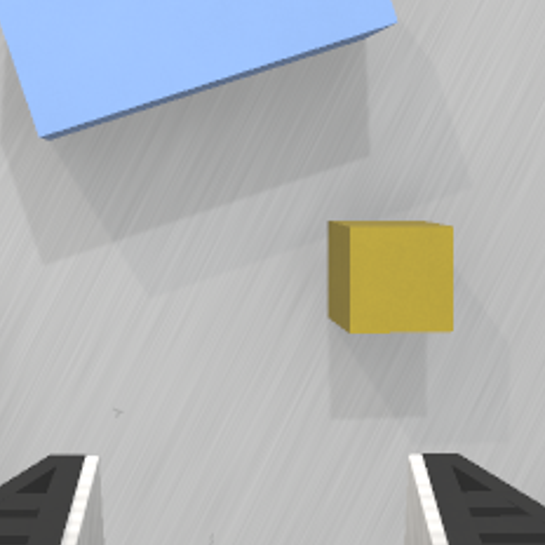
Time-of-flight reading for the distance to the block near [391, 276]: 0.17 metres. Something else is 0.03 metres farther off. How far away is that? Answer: 0.2 metres
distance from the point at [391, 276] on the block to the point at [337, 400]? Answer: 0.031 metres
